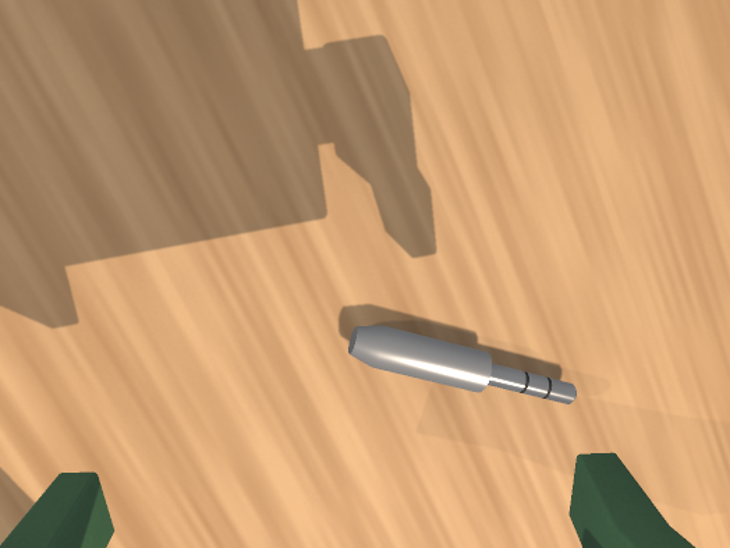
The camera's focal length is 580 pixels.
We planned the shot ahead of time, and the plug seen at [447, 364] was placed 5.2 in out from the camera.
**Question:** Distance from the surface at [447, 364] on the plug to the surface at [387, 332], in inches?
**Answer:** 0.6

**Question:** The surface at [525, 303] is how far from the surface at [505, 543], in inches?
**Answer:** 2.6

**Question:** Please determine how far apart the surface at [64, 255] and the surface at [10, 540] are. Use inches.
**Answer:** 2.5

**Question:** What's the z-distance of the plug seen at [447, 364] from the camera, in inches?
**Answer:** 5.2

